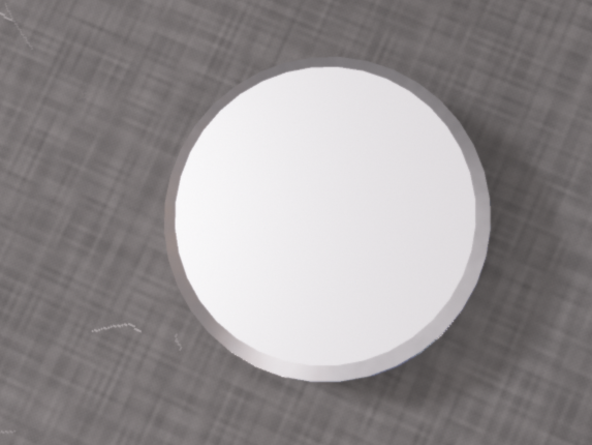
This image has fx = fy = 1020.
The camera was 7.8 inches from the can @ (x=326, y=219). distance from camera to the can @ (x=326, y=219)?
7.8 inches.
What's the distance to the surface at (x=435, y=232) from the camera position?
About 7.7 inches.
